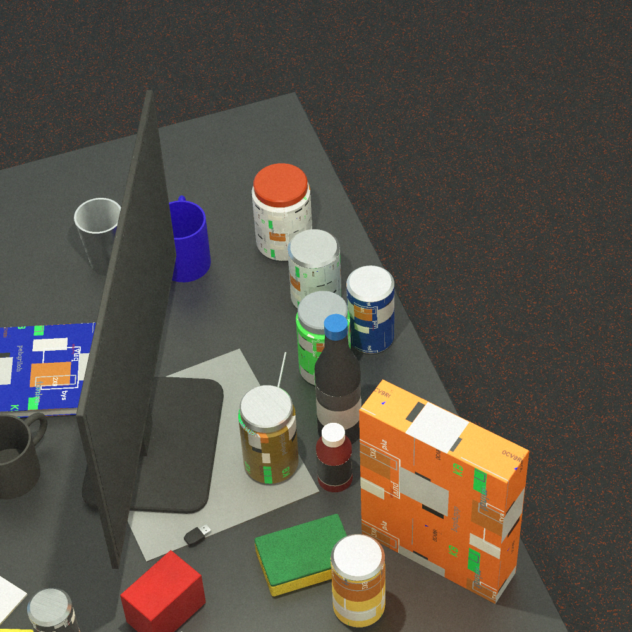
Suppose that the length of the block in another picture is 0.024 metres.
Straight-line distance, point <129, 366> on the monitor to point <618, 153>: 2.14 metres.
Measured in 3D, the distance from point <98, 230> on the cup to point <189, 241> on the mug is 0.16 metres.
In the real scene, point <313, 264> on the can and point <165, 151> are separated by 0.43 metres, point to point.
